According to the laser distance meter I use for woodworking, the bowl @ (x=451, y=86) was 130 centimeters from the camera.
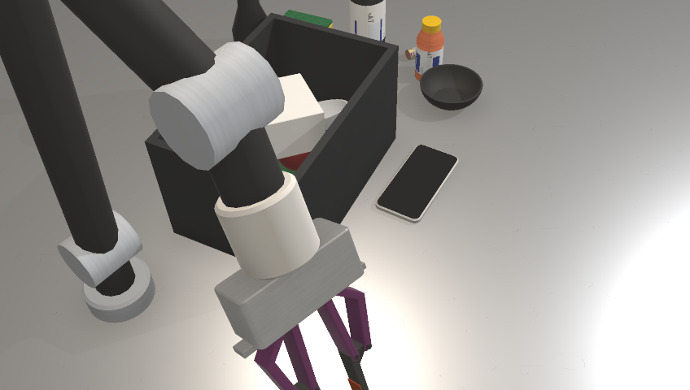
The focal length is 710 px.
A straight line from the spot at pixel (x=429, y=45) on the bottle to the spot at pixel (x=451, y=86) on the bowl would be 9 centimeters long.
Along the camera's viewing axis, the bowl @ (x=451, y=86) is 130 centimeters out.
